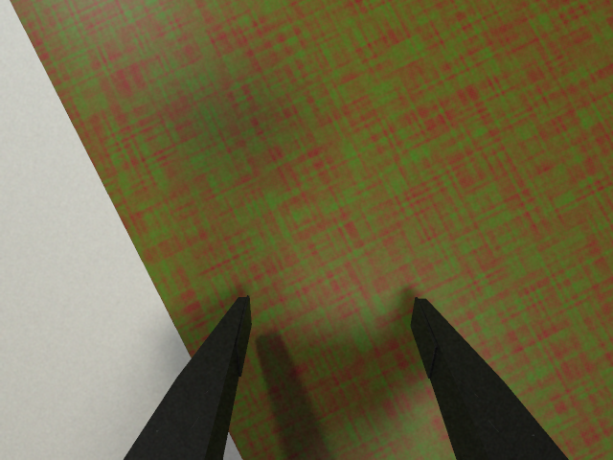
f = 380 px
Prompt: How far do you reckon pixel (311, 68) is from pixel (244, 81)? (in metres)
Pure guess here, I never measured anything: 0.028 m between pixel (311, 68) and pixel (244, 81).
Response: ~0.032 m

